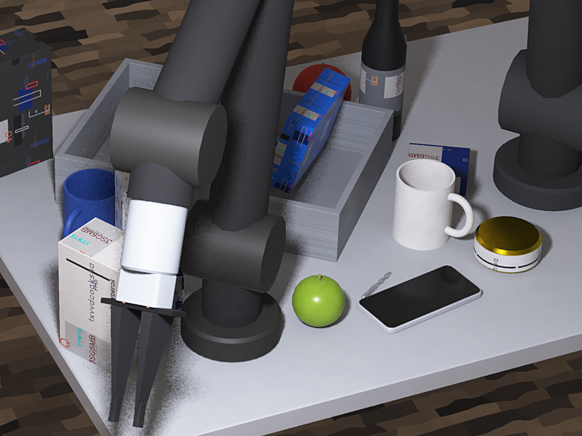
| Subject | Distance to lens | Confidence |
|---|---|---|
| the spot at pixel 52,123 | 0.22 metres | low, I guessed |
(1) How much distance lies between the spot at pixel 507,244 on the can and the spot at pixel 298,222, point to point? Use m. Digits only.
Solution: 0.26
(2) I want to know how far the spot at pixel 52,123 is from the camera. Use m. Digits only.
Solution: 3.37
